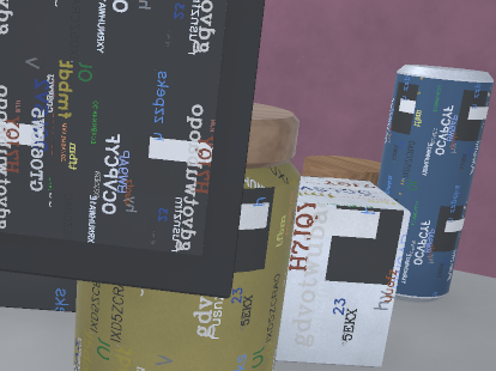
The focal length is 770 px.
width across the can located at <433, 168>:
5.2 cm.
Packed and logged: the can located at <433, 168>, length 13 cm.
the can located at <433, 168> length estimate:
13 cm.
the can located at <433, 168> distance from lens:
42.1 cm.
